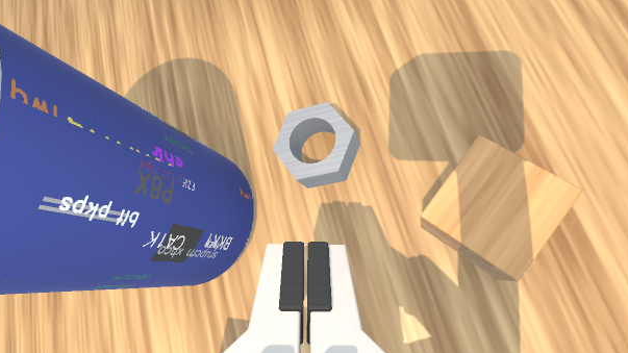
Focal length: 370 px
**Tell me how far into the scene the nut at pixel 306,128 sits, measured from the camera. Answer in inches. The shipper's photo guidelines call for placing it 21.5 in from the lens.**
The nut at pixel 306,128 sits about 6.7 in away.

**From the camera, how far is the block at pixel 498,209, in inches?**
It's about 4.6 in away.

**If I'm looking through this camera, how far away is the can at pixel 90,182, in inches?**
The can at pixel 90,182 sits about 3.4 in away.

